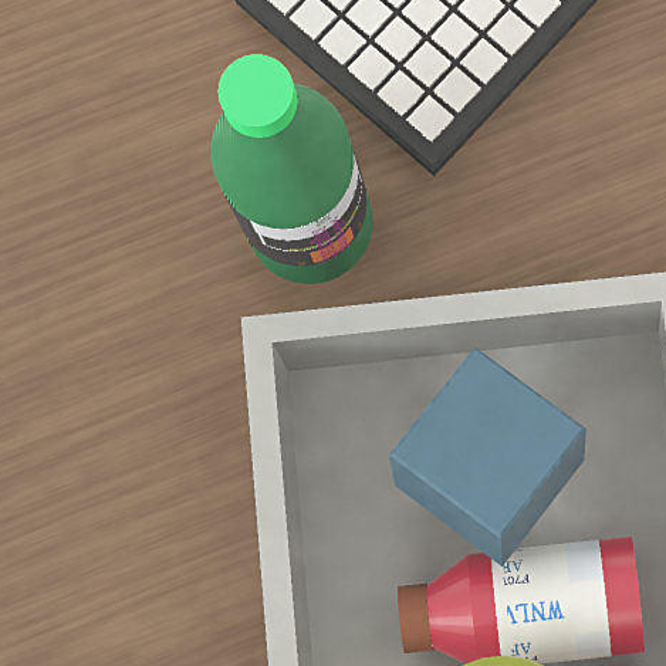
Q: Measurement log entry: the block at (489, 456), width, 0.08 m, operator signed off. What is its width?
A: 0.08 m
